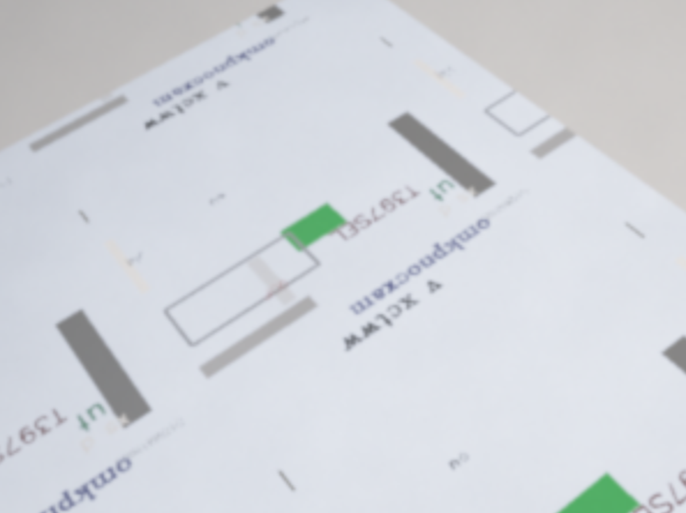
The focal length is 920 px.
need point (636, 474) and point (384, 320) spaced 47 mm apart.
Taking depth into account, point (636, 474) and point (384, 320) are 64 mm apart.
